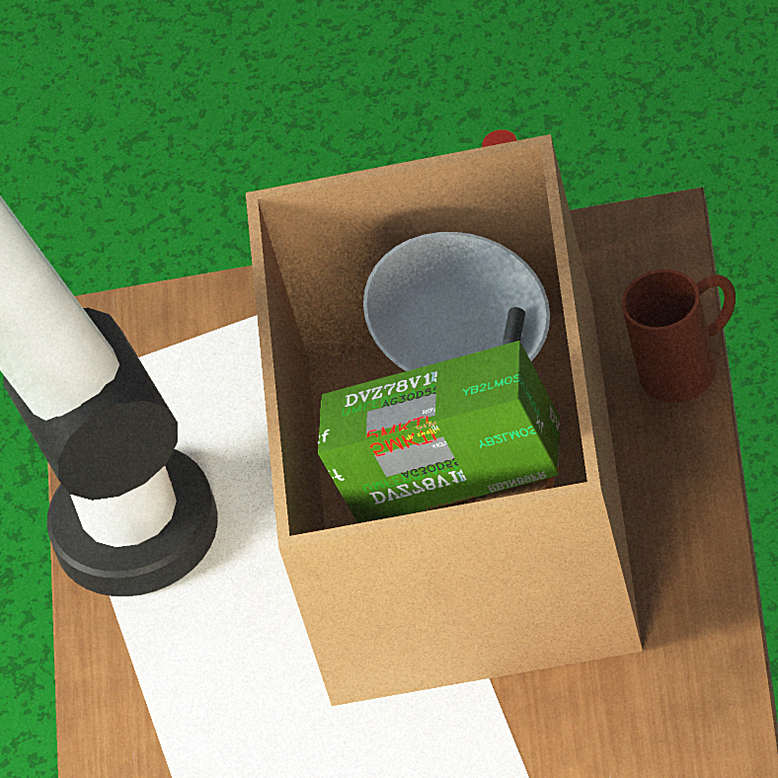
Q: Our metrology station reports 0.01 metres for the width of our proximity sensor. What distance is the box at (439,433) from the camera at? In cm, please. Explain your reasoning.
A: True size ≈ 11.2 cm
Endpoints: (420, 367), (457, 501)
Size in pixels = √((457 − 420)² + (501 − 367)²) = 139 px
Focal length ≈ 5490 px
Distance = focal length × true size ÷ size in pixels = 5490 × 11.2 ÷ 139 = 442.4 cm
